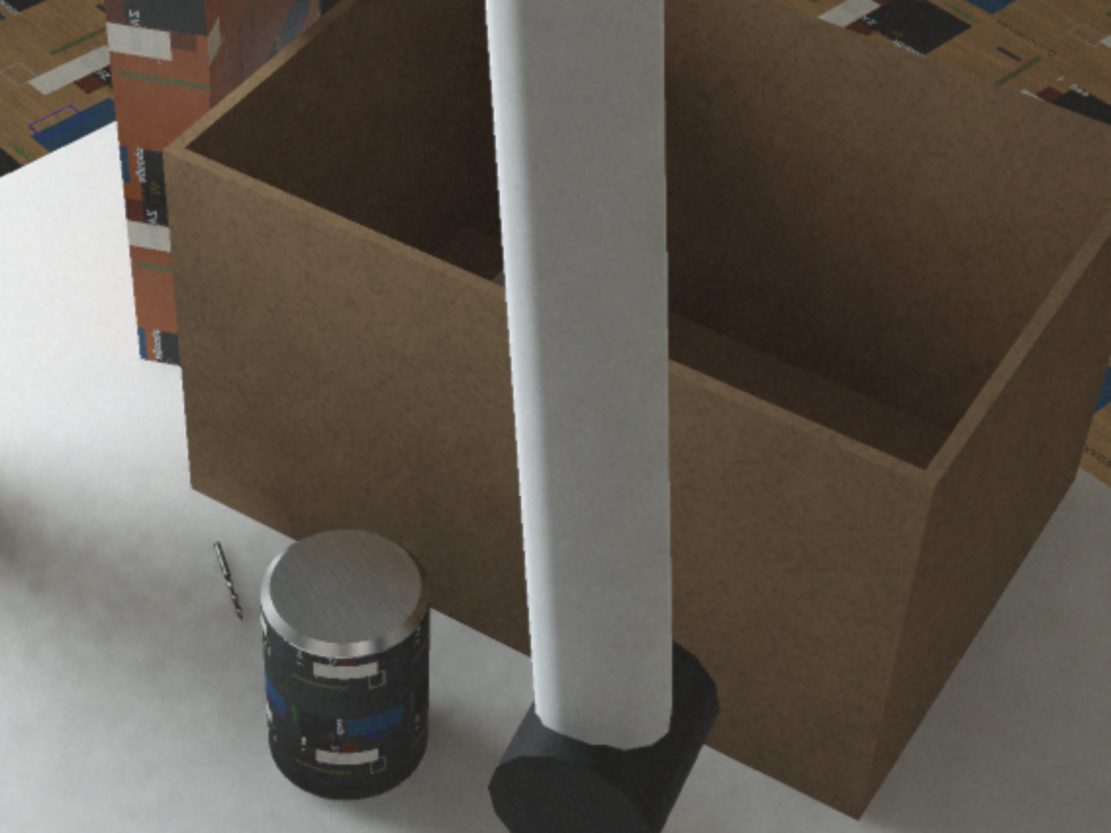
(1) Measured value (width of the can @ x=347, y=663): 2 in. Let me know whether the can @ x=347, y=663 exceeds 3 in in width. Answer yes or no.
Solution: no
